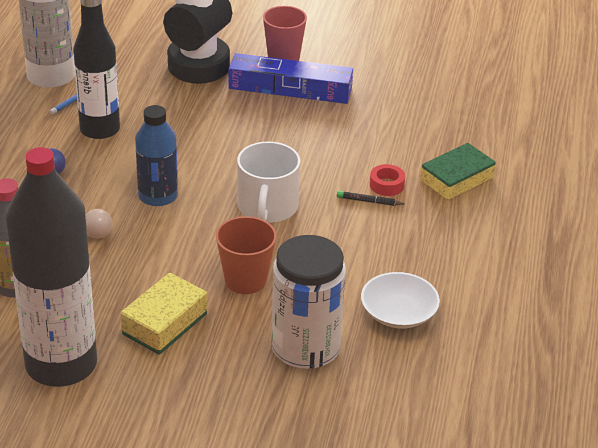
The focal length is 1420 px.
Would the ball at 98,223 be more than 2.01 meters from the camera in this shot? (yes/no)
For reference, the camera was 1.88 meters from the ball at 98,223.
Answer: No
